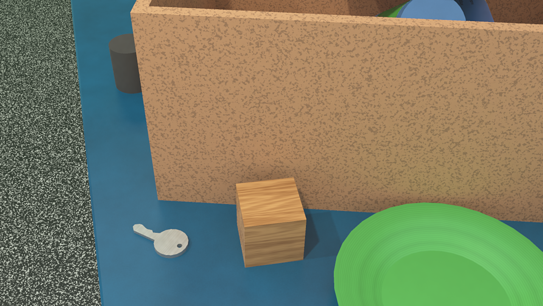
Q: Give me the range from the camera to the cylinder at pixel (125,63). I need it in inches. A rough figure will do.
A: Roughly 23 inches
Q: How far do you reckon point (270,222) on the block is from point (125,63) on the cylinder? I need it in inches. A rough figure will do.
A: Roughly 10 inches
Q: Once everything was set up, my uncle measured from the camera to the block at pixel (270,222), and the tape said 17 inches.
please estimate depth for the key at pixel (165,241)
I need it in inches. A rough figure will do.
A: Roughly 19 inches
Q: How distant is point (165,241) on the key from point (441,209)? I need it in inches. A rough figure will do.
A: Roughly 9 inches
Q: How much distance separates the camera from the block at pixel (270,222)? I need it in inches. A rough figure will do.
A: 17 inches
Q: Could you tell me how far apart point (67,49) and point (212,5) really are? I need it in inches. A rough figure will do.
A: Roughly 60 inches
